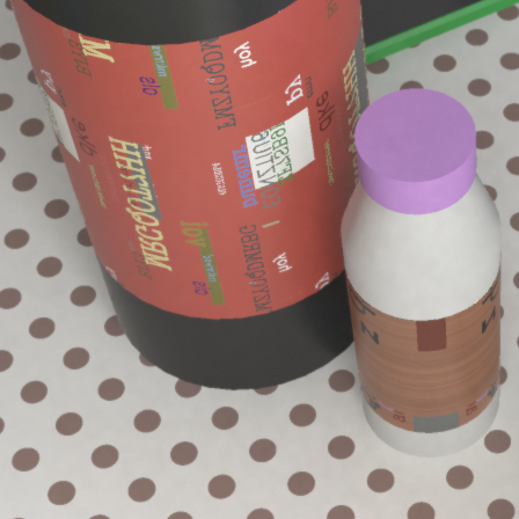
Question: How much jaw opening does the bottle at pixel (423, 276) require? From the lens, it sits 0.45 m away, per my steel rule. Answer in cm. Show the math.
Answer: Depth = 45.0 cm (your figure)
Edges: (345, 272), (499, 272)
Span in pixels = 499 - 345 = 154 px
Focal length ≈ 1680 px
True span = depth × span in pixels / focal length = 45.0 × 154 / 1680 = 4.1 cm
